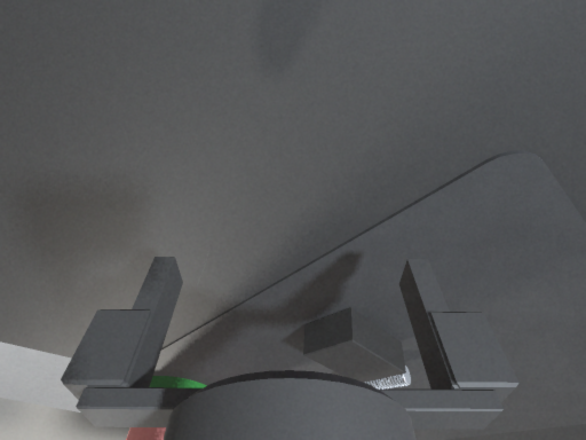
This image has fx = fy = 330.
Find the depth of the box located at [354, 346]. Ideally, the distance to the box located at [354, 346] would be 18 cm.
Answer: 21.1 cm
